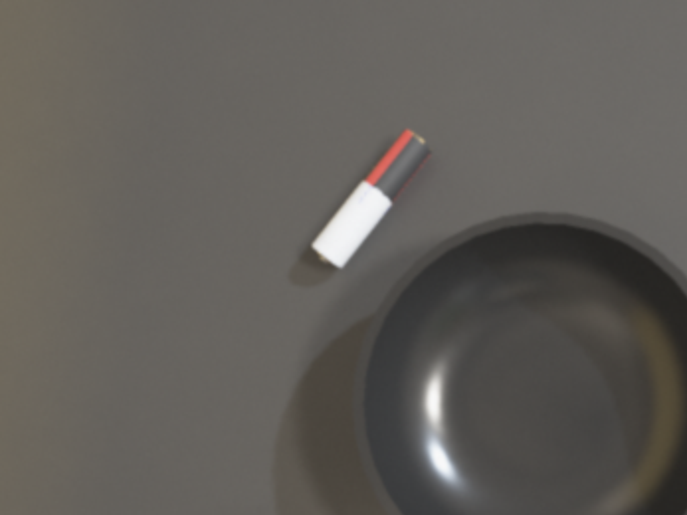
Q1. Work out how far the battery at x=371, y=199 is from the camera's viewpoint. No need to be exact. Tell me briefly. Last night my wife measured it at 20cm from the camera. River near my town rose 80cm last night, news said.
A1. The depth is 20cm.

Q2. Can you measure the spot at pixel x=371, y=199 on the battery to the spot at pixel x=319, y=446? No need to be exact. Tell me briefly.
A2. I get 6cm.

